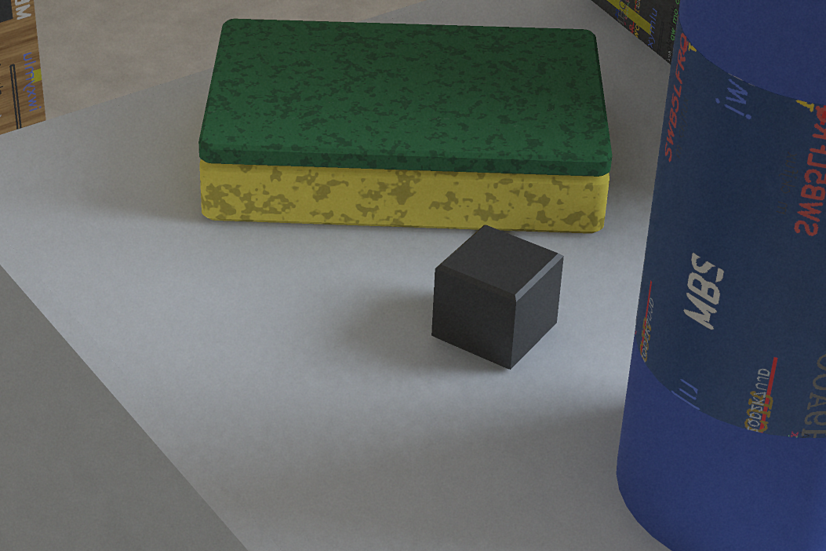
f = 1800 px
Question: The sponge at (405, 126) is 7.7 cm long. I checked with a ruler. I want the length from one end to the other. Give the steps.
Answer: True span = 7.7 cm (given)
There's nothing to calculate: the length is 7.7 cm.
